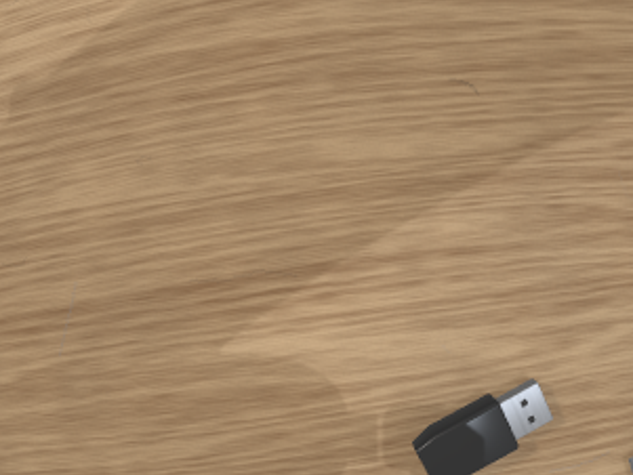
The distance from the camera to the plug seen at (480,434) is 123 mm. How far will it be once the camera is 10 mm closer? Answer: That comes to 113 mm.
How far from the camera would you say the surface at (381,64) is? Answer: 129 mm from the camera.
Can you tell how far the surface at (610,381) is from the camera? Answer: Depth: 131 mm.
